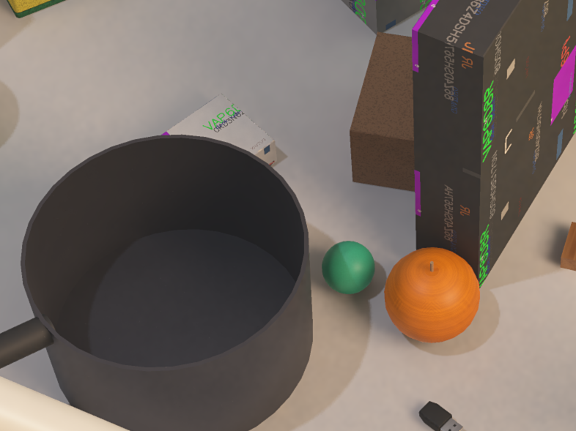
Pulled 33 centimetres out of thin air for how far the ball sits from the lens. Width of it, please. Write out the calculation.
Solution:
Distance ≈ 148.9 cm
Edge pixels: (322, 267), (374, 267)
Size in the image = 374 - 322 = 52 px
Focal length ≈ 2010 px
Real size = distance * size in the image / focal length = 148.9 * 52 / 2010 = 3.9 cm
